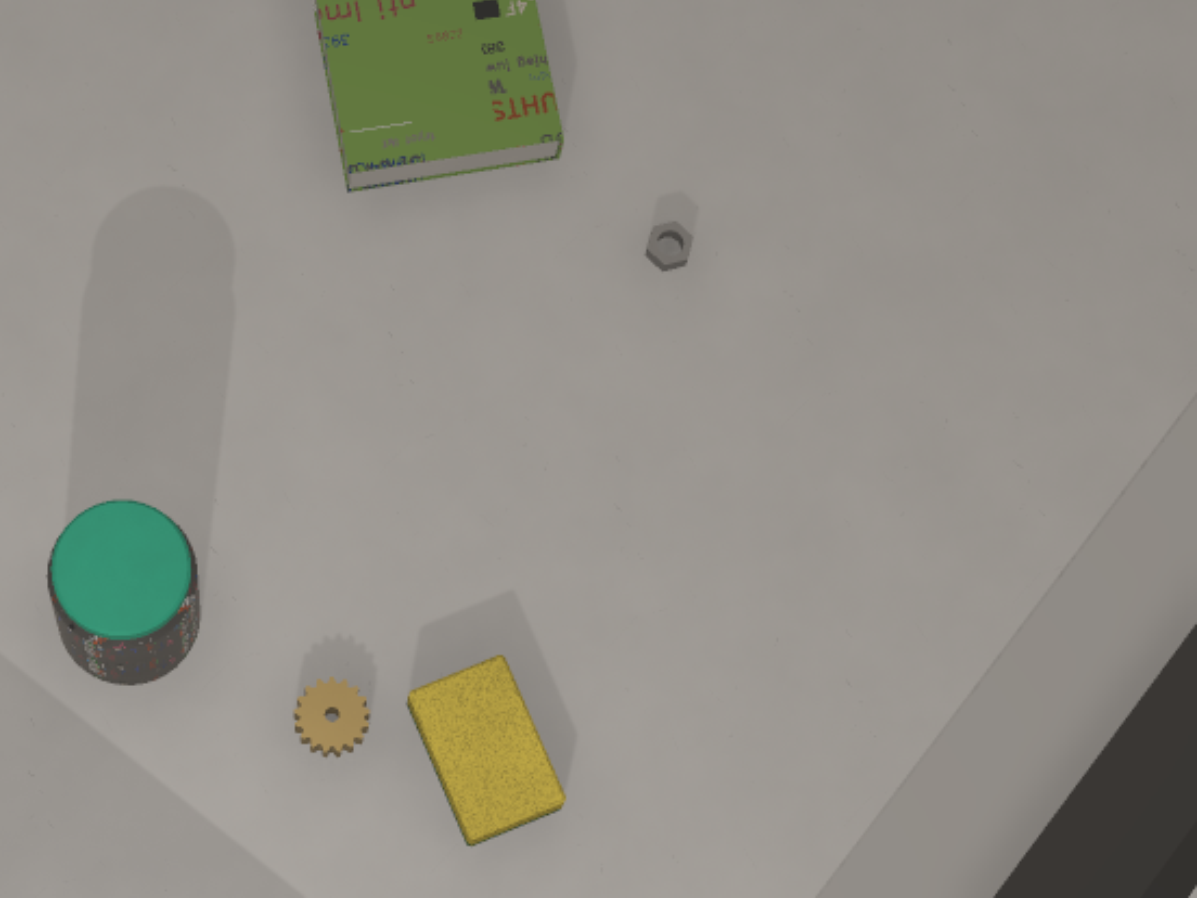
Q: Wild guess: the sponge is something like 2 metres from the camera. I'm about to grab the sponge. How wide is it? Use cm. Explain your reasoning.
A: Depth: about 206.6 cm
Opposite edges: (437, 770), (535, 729)
Size in the image = sqrt((535 - 437)^2 + (770 - 729)^2) = 106 px
Focal length: about 3550 px
Real size = depth * size in the image / focal length = 206.6 * 106 / 3550 = 6.2 cm
